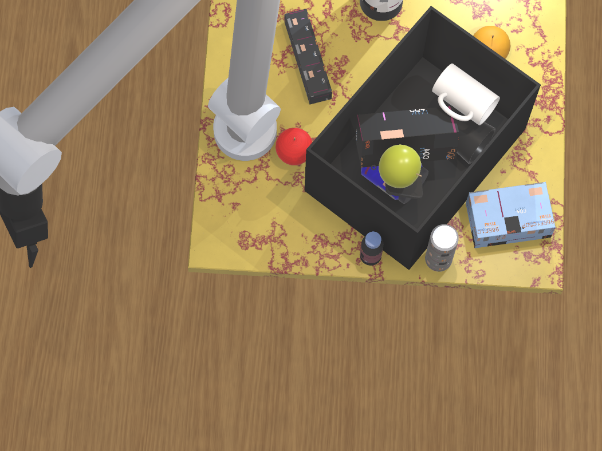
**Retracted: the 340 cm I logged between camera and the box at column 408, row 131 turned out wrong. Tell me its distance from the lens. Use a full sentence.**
The range from the camera to the box at column 408, row 131 is 336 cm.

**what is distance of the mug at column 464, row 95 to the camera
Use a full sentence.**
The camera sees the mug at column 464, row 95 at a depth of 339 cm.

